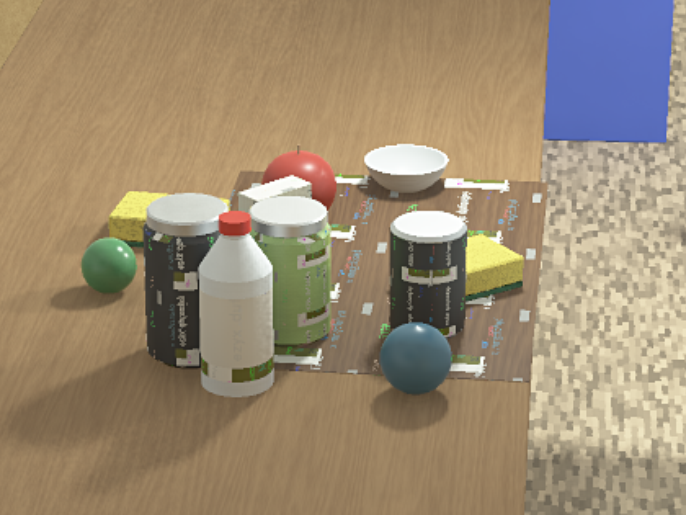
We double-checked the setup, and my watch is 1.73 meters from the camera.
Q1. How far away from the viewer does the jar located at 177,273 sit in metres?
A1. around 2.44 meters

